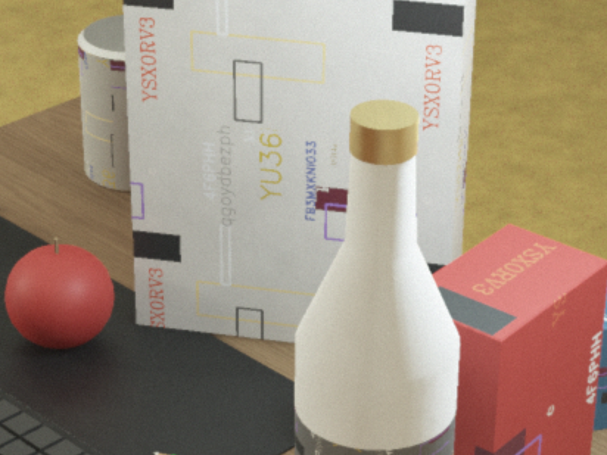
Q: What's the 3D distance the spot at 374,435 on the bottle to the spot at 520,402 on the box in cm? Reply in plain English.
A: Approximately 12 cm.
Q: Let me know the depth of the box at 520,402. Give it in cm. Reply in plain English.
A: Roughly 99.2 cm.
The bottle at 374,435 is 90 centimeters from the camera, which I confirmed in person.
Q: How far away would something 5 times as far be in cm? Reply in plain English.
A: It works out to 450 cm.
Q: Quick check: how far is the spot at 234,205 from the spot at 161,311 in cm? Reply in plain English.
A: It comes to 9.6 cm.
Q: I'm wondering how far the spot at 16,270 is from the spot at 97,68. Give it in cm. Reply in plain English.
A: I get 21.2 cm.
